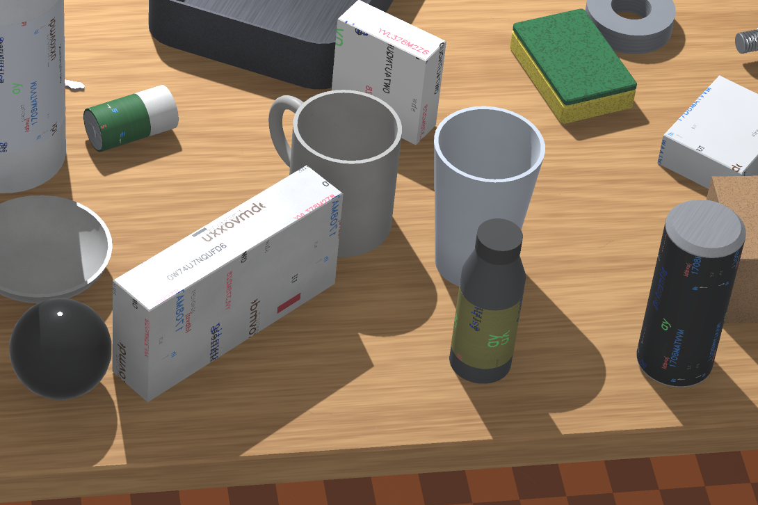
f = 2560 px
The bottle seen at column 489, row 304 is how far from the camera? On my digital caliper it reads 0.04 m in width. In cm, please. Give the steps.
True size ≈ 4.0 cm (given)
Opposite edges: (457, 295), (520, 305)
Size in the image = √((520 − 457)² + (305 − 295)²) = 64 px
Depth = focal length × true size / size in the image = 2560 × 4.0 / 64 = 160.0 cm
